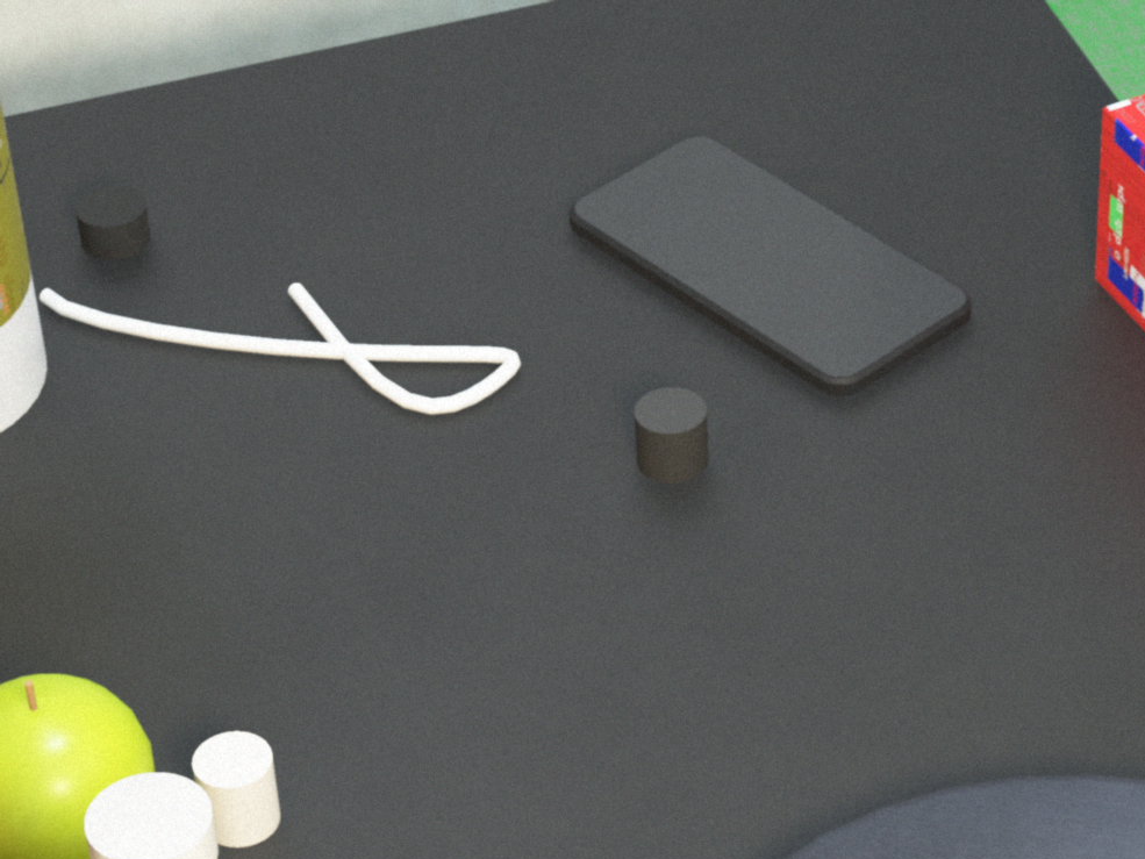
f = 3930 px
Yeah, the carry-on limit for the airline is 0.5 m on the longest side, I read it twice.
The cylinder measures 0.023 m across.
